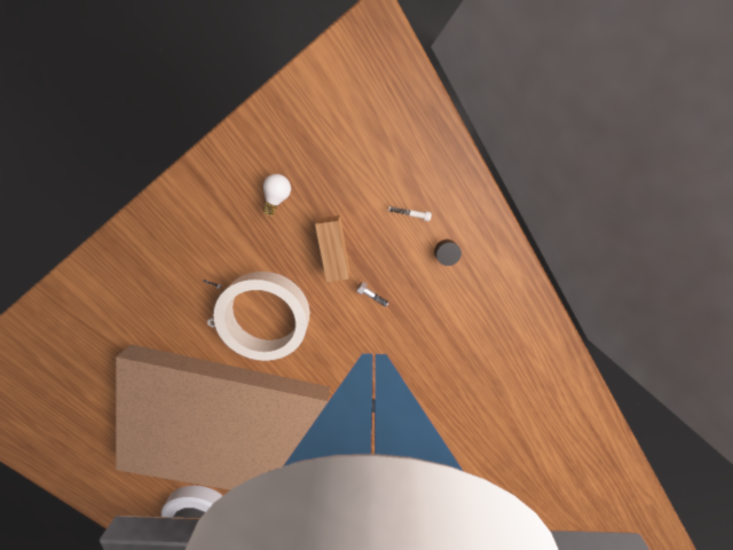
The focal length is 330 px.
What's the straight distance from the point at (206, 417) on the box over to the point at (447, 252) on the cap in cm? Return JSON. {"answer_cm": 34.1}
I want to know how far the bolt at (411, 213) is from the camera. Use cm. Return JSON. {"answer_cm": 32.8}
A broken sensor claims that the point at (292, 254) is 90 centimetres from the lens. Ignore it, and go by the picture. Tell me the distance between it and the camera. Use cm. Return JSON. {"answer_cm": 35.1}
